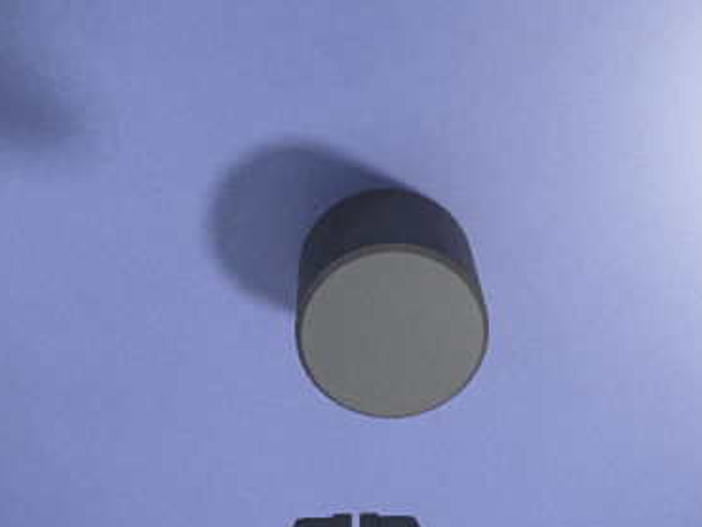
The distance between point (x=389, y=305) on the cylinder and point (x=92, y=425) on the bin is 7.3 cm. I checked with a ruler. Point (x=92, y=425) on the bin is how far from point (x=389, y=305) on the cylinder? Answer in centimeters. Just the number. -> 7.3
